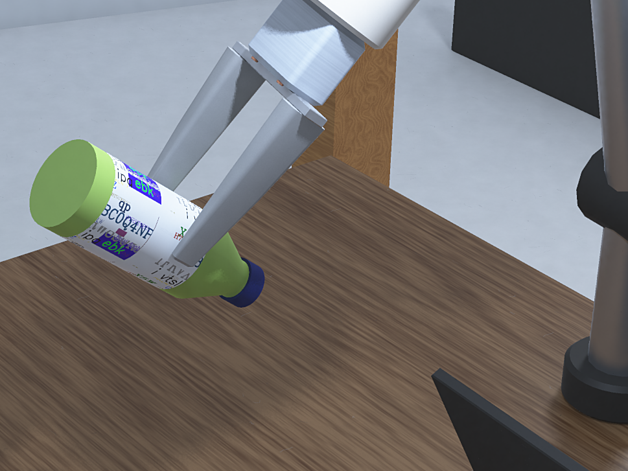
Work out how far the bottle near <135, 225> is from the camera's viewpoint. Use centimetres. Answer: Looks like 105.3cm.
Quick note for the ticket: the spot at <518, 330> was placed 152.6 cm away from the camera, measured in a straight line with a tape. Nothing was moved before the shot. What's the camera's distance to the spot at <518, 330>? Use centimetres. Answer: That's 152.6cm.
